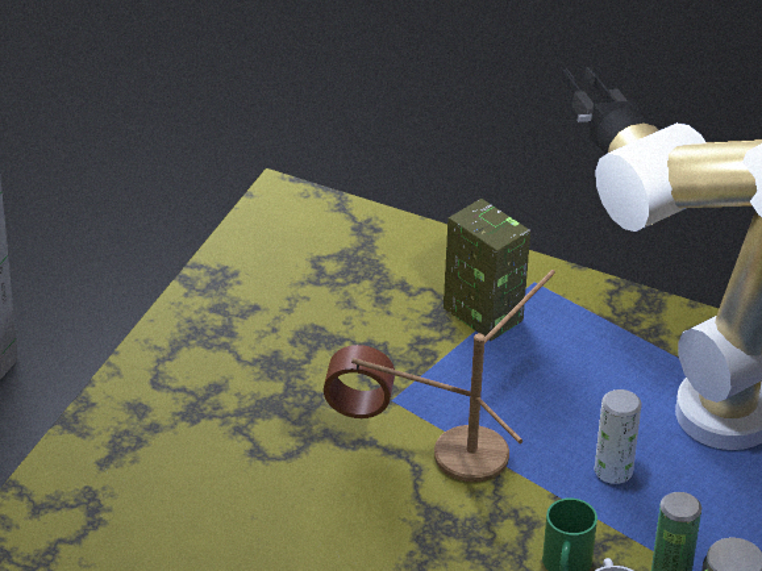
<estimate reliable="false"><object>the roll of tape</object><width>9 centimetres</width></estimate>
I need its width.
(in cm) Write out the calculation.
Depth ≈ 329.3 cm
Edge pixels: (326, 373), (392, 389)
Size in pixels = √((392 - 326)² + (389 - 373)²) = 68 px
Focal length ≈ 2450 px
Real size = depth × size in pixels / focal length = 329.3 × 68 / 2450 = 9.1 cm
